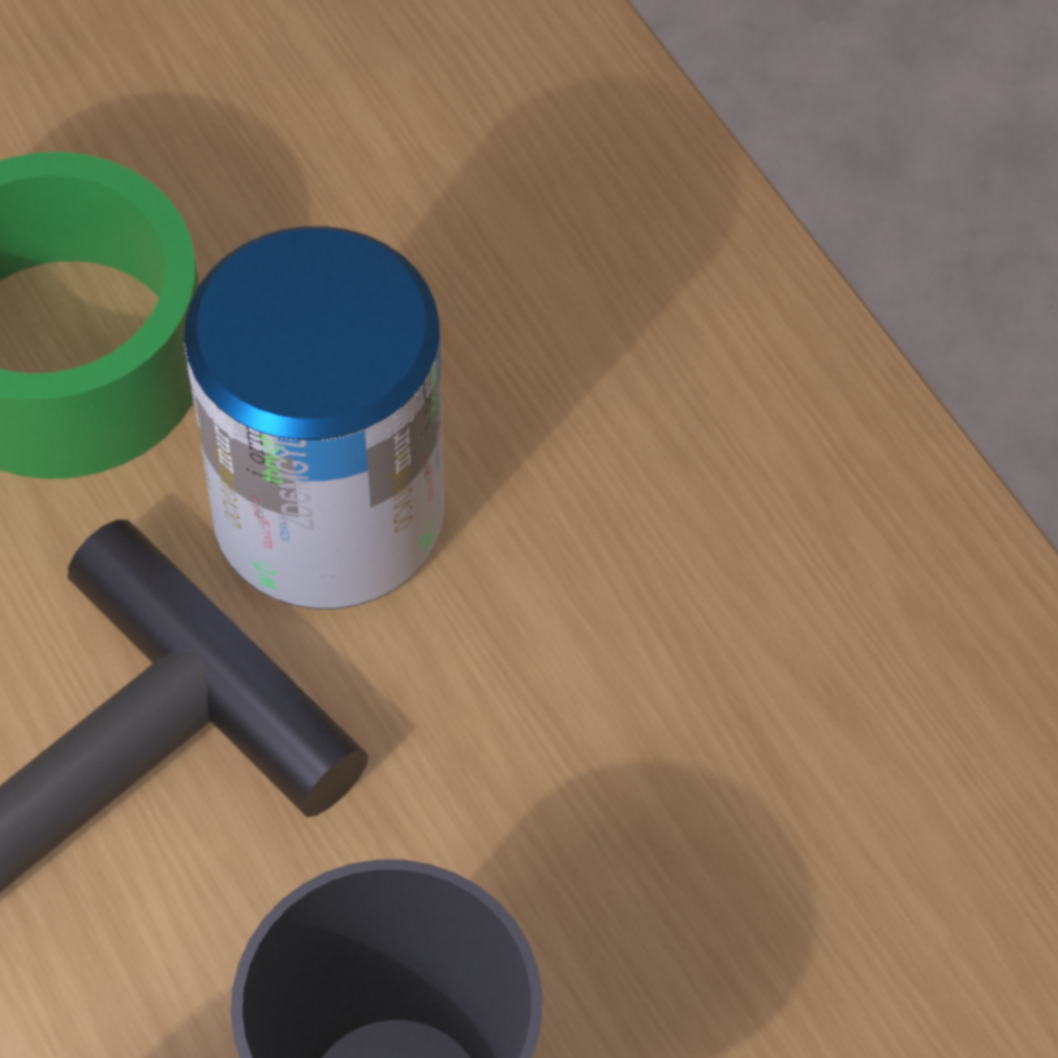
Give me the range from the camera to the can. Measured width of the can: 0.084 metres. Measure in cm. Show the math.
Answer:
True size ≈ 8.4 cm, as given
Edges: (200, 436), (441, 398)
Size in pixels = sqrt((441 - 200)^2 + (436 - 398)^2) = 244 px
Focal length ≈ 2930 px
Depth = focal length * true size / size in pixels = 2930 * 8.4 / 244 = 100.9 cm
